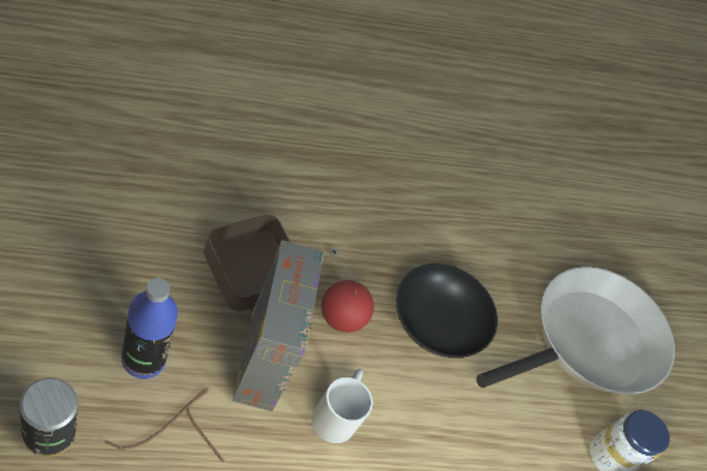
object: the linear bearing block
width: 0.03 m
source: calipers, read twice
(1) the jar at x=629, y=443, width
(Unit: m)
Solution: approximately 0.07 m
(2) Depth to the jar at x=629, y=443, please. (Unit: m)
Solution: approximately 1.31 m
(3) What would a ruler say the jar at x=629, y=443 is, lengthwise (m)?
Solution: approximately 0.12 m
